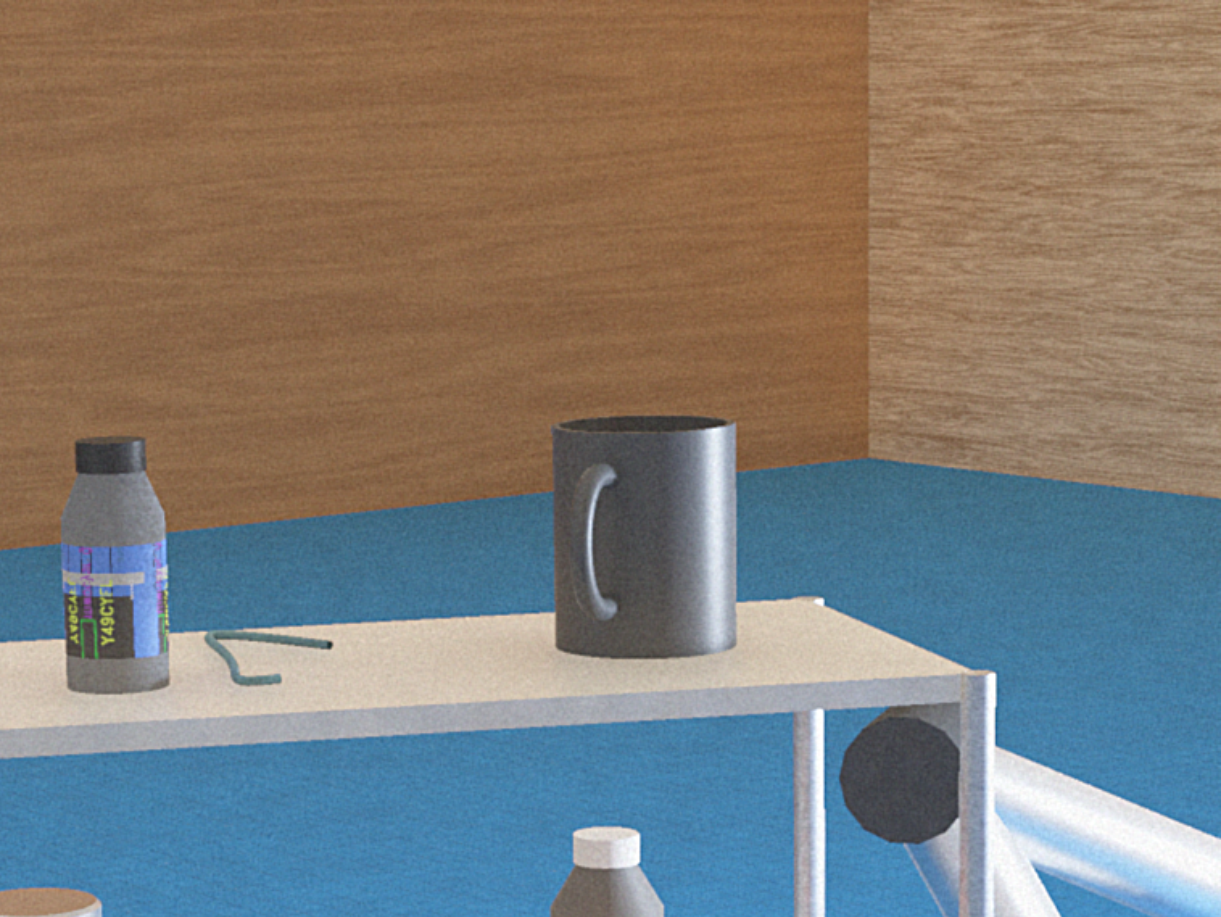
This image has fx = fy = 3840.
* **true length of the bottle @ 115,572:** 11 centimeters
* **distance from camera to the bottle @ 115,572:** 160 centimeters
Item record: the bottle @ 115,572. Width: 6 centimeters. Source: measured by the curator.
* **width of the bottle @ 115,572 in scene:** 6 centimeters
